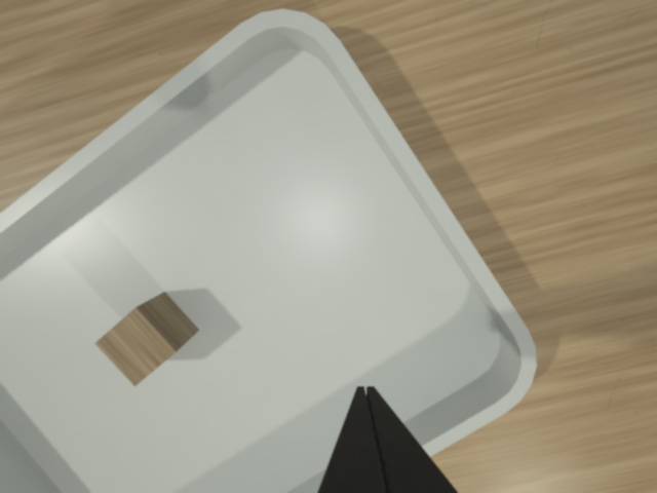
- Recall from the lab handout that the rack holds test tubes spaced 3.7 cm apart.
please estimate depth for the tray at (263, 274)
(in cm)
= 18.1
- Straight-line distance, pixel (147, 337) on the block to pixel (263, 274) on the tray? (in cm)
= 5.7
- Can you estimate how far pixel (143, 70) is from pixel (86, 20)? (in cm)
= 3.4
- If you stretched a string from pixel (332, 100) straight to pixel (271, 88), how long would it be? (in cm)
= 2.8
